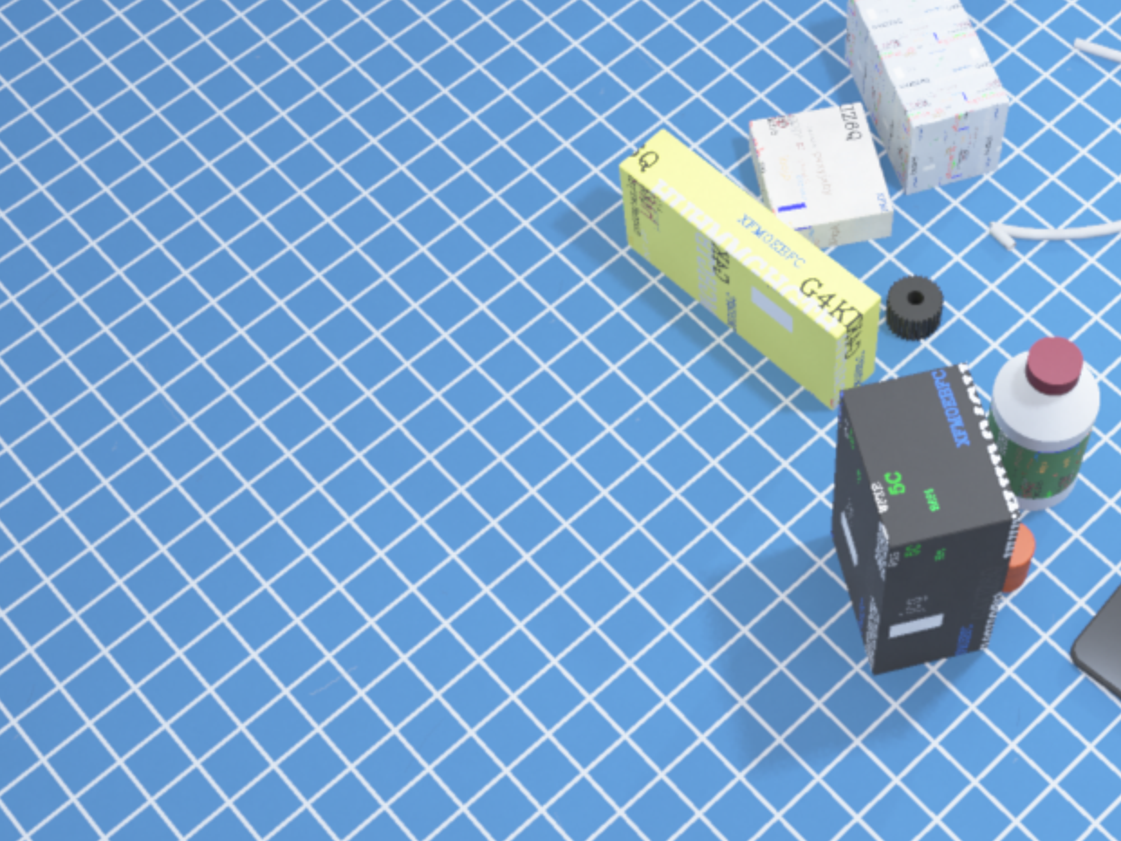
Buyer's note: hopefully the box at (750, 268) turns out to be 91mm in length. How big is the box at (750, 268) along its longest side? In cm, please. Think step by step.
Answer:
Depth ≈ 112.0 cm
Edge pixels: (621, 163), (872, 366)
Size in the image = sqrt((872 - 621)^2 + (366 - 163)^2) = 323 px
Focal length ≈ 1880 px
Real size = depth * size in the image / focal length = 112.0 * 323 / 1880 = 19.2 cm
